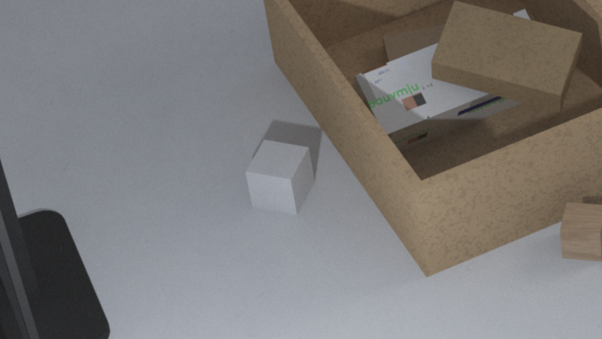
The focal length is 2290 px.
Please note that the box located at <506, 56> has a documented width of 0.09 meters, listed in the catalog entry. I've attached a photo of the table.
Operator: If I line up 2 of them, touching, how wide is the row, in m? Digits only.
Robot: 0.18
